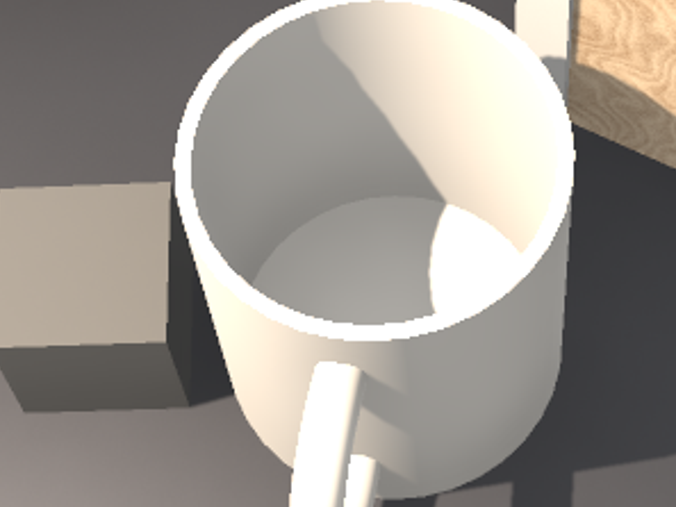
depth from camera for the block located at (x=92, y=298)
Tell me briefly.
It's 444 mm away.
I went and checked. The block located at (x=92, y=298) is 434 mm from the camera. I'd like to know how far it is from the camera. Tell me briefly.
The camera is 434 mm from the block located at (x=92, y=298).
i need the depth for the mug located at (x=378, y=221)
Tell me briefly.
The depth is 473 mm.
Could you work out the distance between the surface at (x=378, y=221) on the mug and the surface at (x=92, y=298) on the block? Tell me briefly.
73 mm
